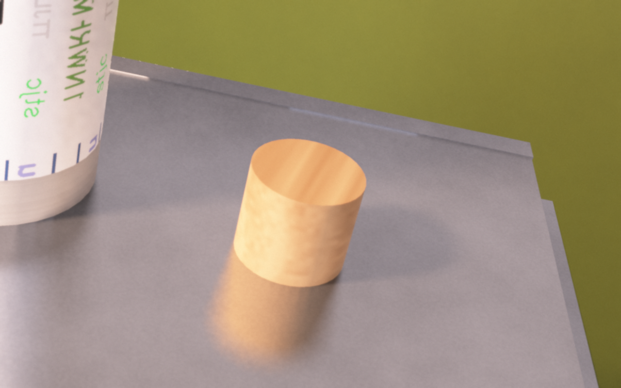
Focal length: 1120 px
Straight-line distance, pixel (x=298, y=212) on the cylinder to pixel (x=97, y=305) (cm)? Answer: Straight line: 5.7 cm.
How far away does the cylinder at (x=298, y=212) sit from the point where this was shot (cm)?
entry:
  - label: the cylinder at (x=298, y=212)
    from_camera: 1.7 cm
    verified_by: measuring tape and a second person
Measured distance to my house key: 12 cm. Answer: I think there's been a mix-up: it looks like 29.6 cm, not 1.7 cm.
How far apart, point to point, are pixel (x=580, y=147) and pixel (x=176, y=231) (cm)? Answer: Roughly 60.3 cm.
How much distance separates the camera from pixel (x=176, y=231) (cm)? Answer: Roughly 31.9 cm from the viewpoint.
